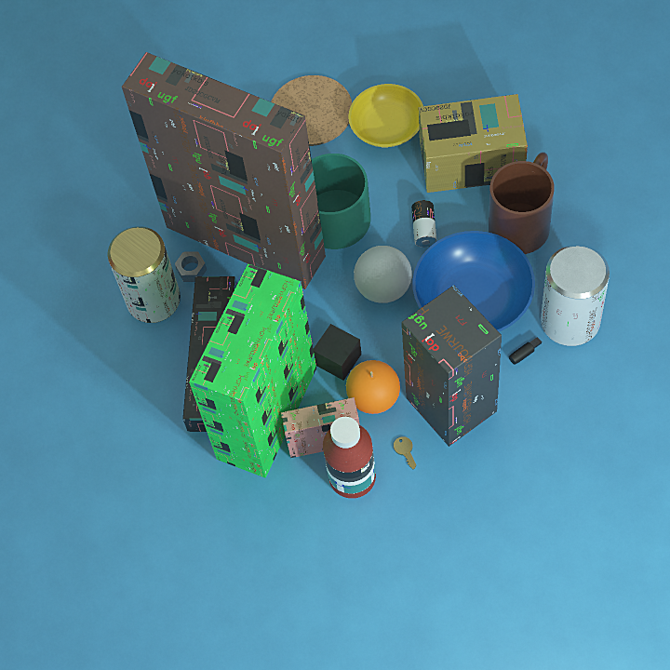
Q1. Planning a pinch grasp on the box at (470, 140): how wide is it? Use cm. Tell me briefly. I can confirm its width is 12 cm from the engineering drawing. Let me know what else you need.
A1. 12 cm wide.

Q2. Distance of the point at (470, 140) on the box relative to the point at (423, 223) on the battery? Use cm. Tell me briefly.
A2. Straight line: 11 cm.

